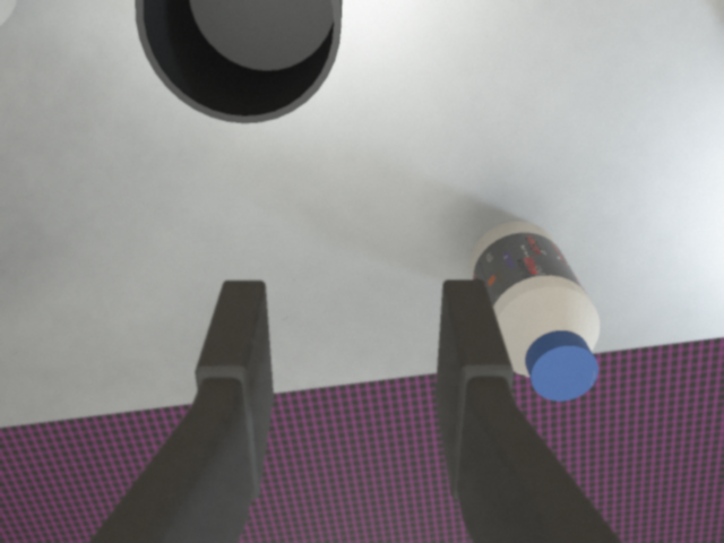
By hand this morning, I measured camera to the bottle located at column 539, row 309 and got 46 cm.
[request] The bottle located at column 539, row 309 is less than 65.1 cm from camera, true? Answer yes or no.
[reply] Yes.
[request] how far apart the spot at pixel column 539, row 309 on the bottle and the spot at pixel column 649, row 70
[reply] Around 19.6 cm.
